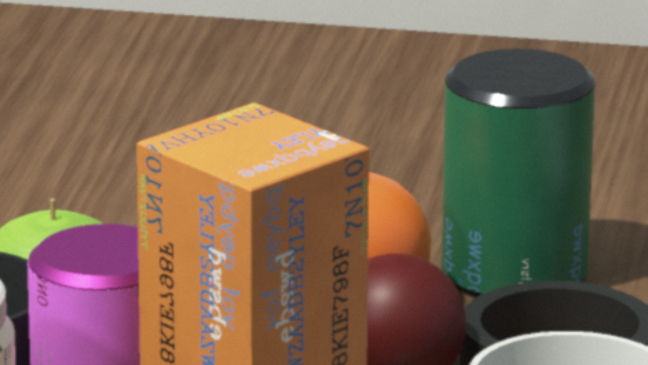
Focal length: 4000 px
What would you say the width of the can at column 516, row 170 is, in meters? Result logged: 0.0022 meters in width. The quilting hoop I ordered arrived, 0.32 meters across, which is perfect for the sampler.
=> Roughly 0.07 meters. The 0.0022 meters figure must have the wrong number or unit.
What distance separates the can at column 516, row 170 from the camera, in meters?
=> ~1.96 meters
